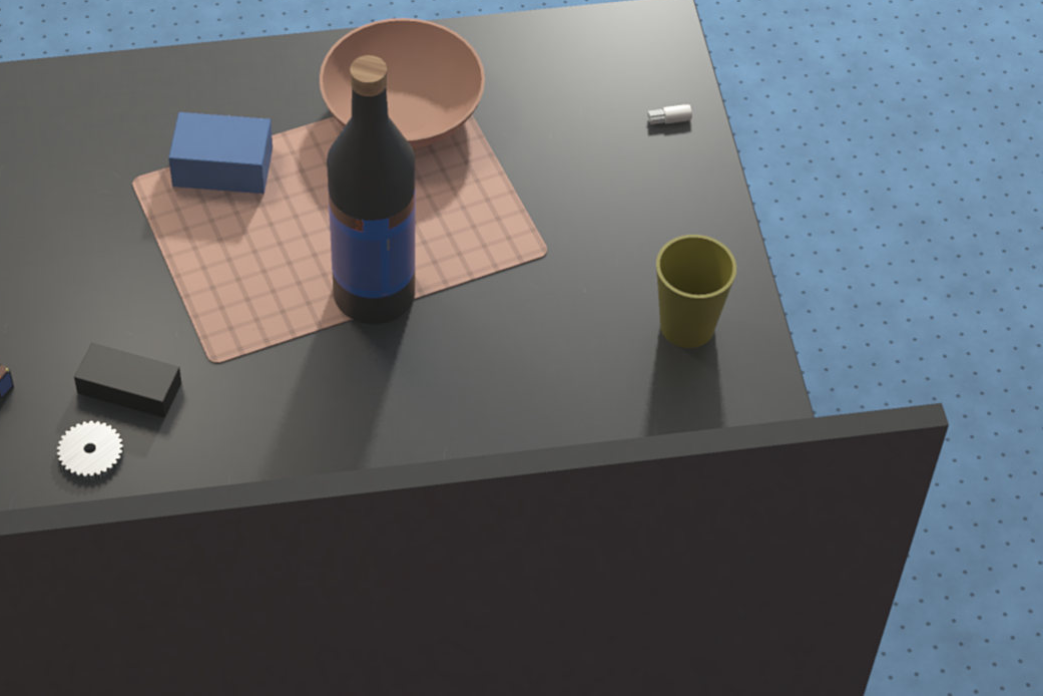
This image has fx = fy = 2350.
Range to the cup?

2.13 m.

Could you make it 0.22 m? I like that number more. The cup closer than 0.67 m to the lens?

No.

